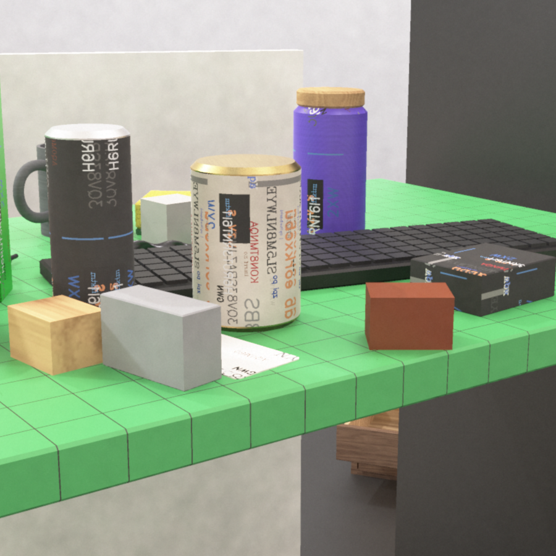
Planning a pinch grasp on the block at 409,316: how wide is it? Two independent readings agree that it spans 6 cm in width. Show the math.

Actual size = 6.0 cm (from the question)
So the width is 6.0 cm.
